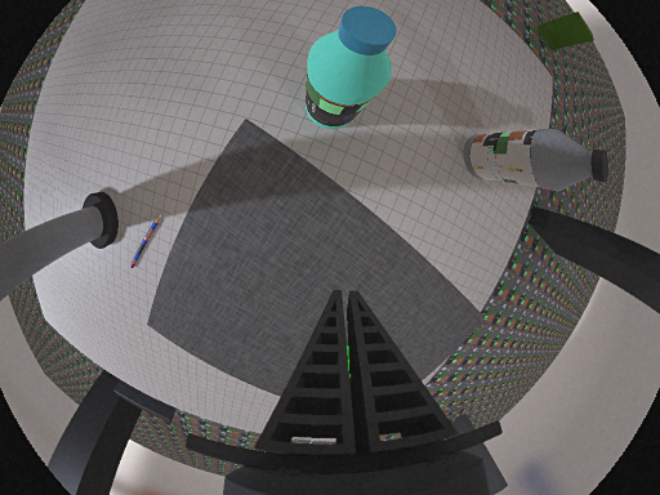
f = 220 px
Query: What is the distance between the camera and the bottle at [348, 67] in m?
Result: 0.104
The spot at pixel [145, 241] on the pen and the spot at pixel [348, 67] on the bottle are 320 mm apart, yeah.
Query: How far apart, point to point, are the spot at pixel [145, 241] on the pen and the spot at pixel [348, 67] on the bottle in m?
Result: 0.32
